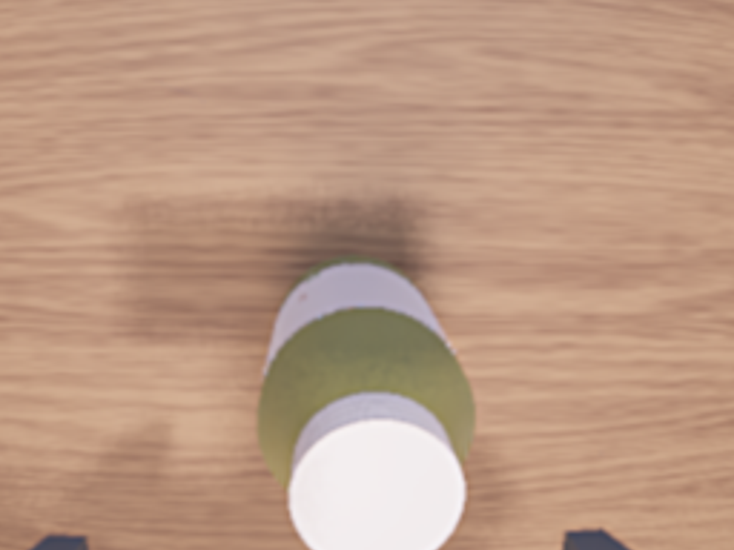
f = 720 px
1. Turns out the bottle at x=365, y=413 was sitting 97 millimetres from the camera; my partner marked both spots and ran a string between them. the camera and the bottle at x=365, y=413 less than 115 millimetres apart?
yes
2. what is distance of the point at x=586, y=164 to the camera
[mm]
175 millimetres
